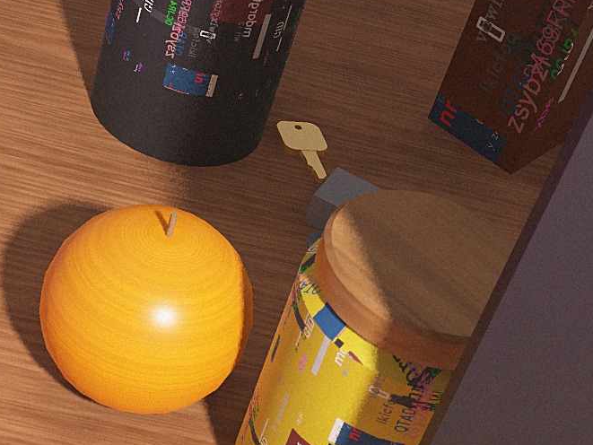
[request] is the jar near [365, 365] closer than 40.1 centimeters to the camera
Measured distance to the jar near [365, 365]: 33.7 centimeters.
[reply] yes
